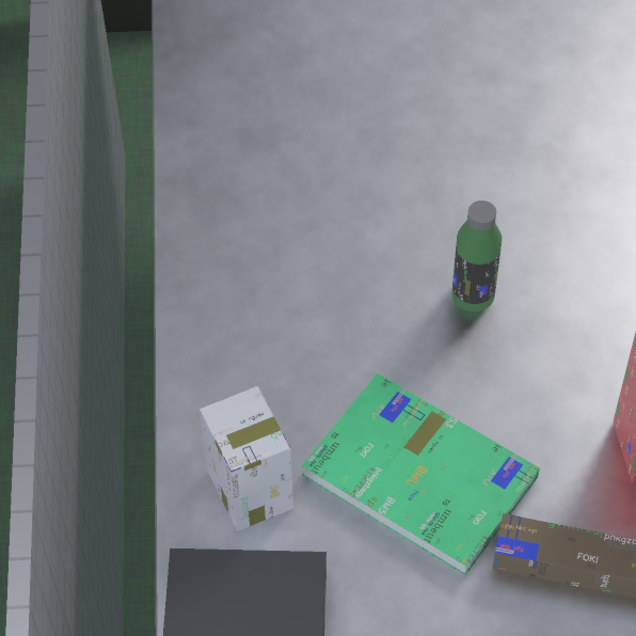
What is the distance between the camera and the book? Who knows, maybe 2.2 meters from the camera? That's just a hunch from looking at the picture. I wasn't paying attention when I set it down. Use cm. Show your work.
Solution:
True size ≈ 20.4 cm
Endpoints: (338, 421), (500, 520)
Apparent size = √((500 - 338)² + (520 - 421)²) = 190 px
Focal length ≈ 1820 px
Distance from the camera = focal length × true size / apparent size = 1820 × 20.4 / 190 = 195.4 cm
